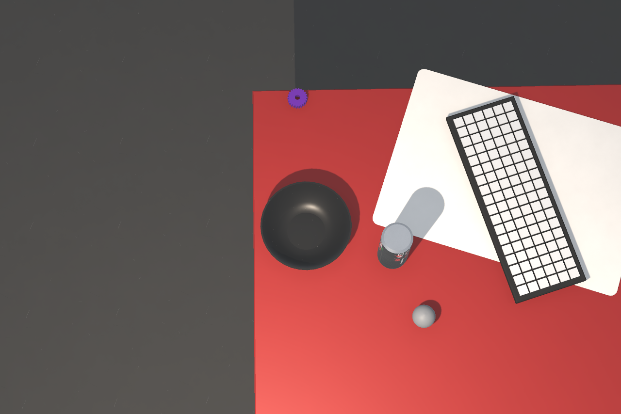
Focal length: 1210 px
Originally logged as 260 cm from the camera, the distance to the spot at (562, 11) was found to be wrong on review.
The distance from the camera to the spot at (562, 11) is 289 cm.
